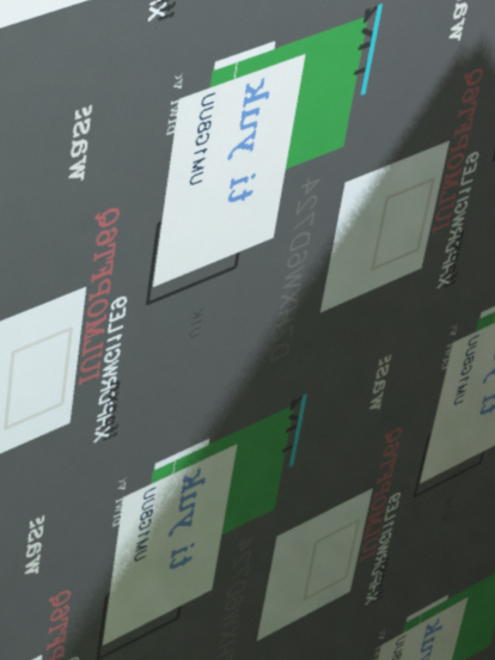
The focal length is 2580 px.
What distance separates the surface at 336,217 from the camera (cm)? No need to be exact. 53
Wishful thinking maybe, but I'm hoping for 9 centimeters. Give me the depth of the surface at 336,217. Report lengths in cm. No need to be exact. 53
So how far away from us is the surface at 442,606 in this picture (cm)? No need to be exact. 66
